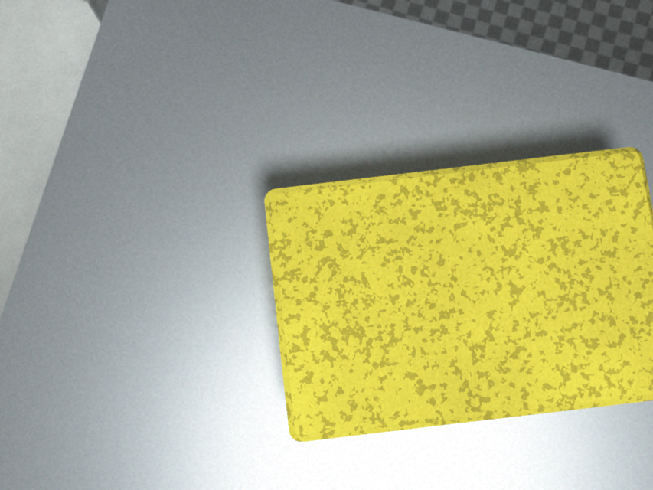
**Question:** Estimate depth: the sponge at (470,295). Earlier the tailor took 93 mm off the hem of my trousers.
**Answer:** 184 mm.

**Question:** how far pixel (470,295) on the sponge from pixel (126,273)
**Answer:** 113 mm.

